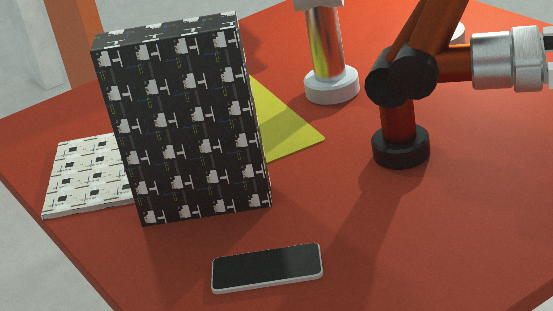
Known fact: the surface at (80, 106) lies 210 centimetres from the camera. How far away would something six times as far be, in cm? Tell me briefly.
Going by the figure you gave, it's 1260 centimetres.
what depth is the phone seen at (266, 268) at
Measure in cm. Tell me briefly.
The camera is 145.8 centimetres from the phone seen at (266, 268).
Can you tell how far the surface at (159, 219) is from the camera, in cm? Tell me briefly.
It's 162.8 centimetres away.
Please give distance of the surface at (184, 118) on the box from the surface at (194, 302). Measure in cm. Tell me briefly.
I get 31 centimetres.
